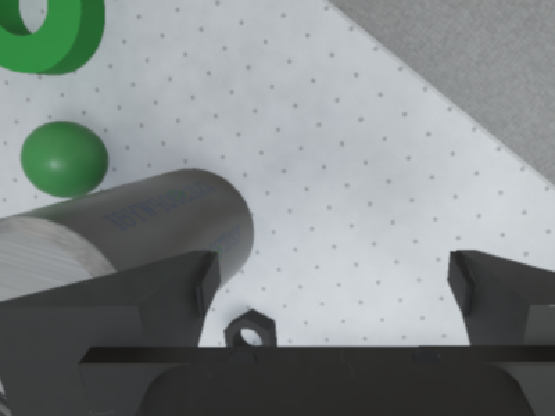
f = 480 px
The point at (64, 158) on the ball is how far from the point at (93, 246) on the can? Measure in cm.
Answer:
10.9
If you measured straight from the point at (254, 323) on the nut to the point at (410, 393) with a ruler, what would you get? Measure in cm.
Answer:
19.2
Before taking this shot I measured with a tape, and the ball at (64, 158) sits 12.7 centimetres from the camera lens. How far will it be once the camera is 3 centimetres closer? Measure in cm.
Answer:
9.7
